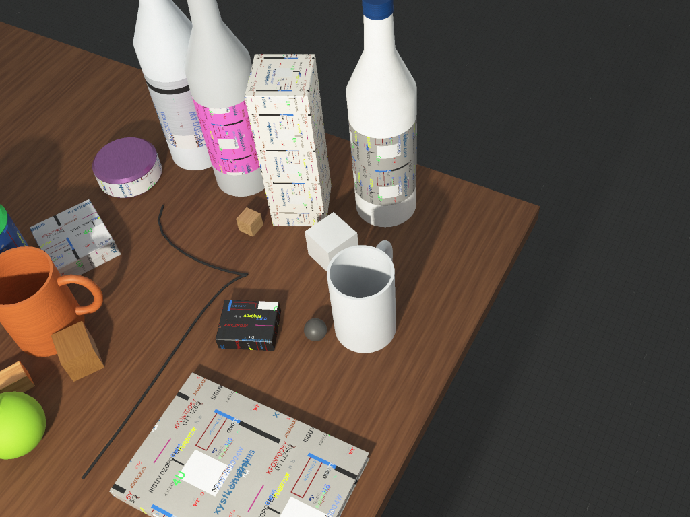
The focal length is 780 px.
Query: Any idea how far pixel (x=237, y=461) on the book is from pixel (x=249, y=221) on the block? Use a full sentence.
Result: The distance from pixel (x=237, y=461) on the book to pixel (x=249, y=221) on the block is 0.305 meters.
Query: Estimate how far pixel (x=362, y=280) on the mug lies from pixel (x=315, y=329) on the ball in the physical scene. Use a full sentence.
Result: From pixel (x=315, y=329) on the ball to pixel (x=362, y=280) on the mug it is 0.074 meters.
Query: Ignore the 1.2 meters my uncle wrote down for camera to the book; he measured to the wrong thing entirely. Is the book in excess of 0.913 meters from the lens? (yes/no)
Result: No
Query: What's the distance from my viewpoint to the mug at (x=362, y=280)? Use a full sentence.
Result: Seen from the camera, the mug at (x=362, y=280) lies at a depth of 0.855 meters.
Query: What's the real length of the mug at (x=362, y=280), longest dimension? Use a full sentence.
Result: The true length of the mug at (x=362, y=280), not its pixel size, is 0.118 meters.
